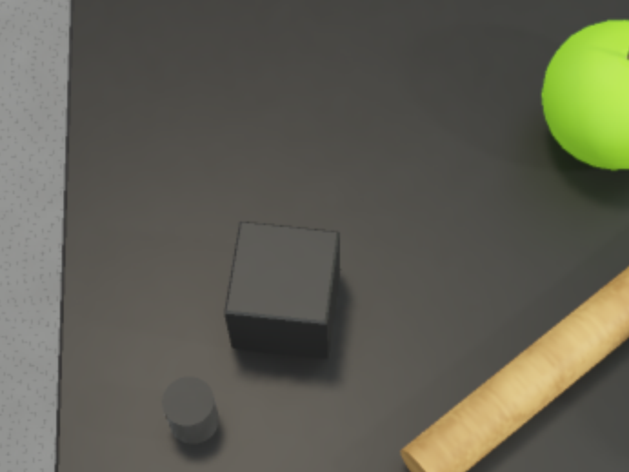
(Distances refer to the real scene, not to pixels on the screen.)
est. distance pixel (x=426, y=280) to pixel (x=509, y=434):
8.8 centimeters
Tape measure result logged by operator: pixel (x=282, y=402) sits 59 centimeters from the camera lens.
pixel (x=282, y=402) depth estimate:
59 centimeters
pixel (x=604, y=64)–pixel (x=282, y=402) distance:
19.4 centimeters
